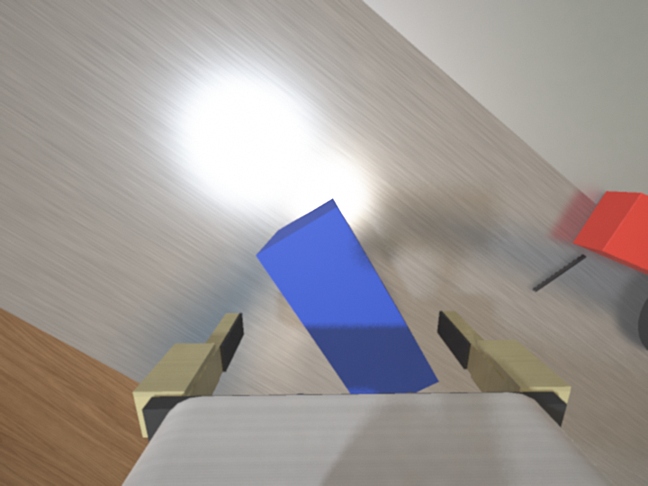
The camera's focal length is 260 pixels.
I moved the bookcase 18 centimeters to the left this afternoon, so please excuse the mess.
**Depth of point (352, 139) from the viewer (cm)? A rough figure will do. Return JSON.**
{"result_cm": 18}

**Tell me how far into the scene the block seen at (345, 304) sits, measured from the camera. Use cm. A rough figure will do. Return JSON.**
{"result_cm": 14}

